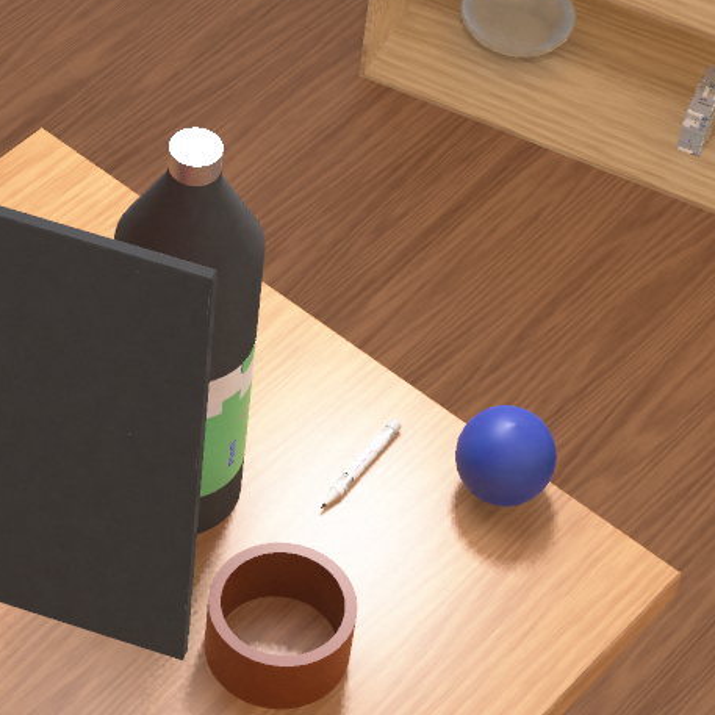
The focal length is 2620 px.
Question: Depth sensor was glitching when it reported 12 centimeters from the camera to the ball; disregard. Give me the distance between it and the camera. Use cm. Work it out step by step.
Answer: Actual span ≈ 6.3 cm
Opposite edges: (470, 490), (540, 421)
Apparent span = sqrt((540 - 470)^2 + (490 - 421)^2) = 98 px
Depth = focal length * actual span / apparent span = 2620 * 6.3 / 98 = 168.4 cm
